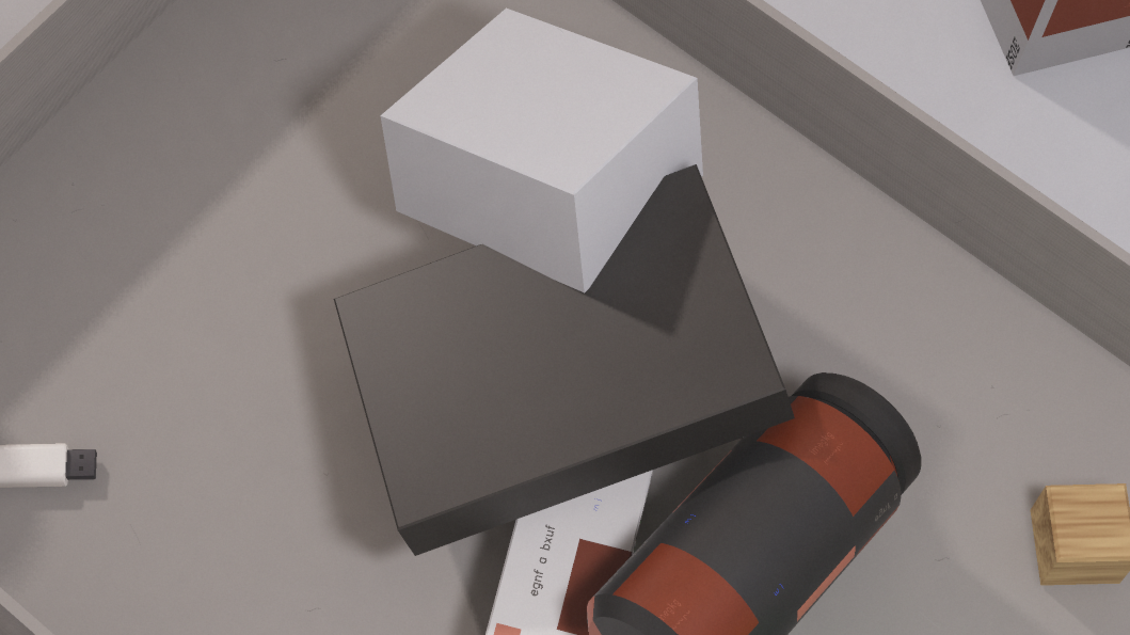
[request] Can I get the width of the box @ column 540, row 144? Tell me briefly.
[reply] Width-wise, the box @ column 540, row 144 comes in at 0.107 meters.
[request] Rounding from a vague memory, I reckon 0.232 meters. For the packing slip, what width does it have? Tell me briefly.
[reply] Edge to edge, the box @ column 540, row 144 spans 0.107 meters.
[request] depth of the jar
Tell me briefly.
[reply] The camera is separated from the jar by 0.918 meters.
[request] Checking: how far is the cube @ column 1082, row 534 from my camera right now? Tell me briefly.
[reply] The cube @ column 1082, row 534 sits 0.972 meters from the camera.
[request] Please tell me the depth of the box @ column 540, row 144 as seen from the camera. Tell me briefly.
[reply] The box @ column 540, row 144 has a depth from the camera of 0.963 meters.
